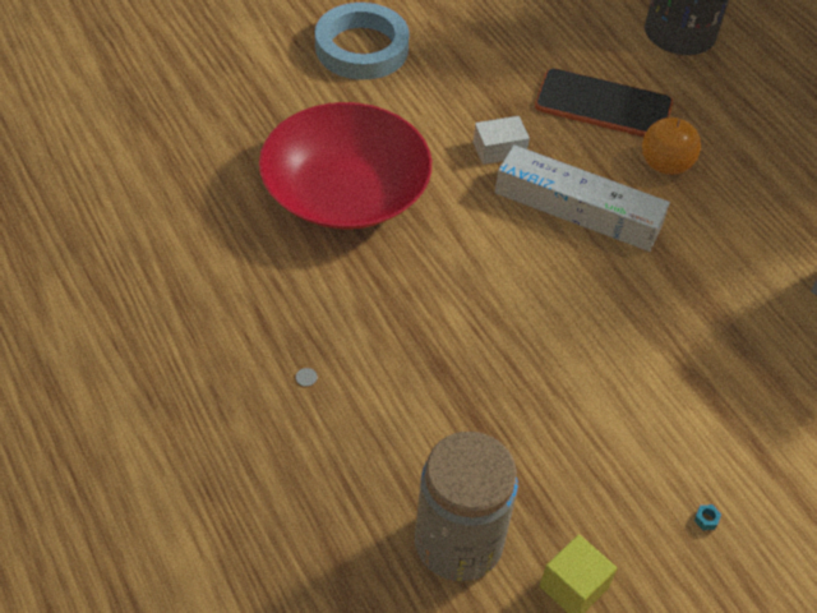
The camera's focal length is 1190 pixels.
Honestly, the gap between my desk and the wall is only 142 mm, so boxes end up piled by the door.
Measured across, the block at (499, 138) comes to 56 mm.
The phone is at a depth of 1344 mm.
